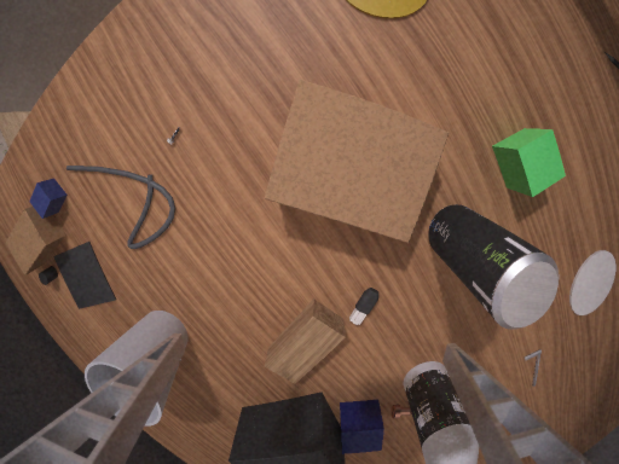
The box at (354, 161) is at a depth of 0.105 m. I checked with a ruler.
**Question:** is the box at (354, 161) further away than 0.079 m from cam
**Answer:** Yes.

